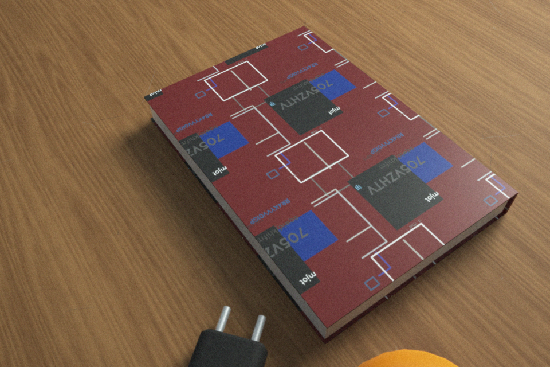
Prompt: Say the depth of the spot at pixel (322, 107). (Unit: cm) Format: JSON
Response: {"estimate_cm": 33}

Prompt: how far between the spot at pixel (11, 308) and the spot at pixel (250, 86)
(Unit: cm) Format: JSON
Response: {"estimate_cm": 20.1}

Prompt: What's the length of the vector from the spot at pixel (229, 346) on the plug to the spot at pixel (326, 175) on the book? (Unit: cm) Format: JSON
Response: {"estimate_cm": 11.3}

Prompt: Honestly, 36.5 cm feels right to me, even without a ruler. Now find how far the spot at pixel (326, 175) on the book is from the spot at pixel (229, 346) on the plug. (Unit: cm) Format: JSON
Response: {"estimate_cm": 11.3}

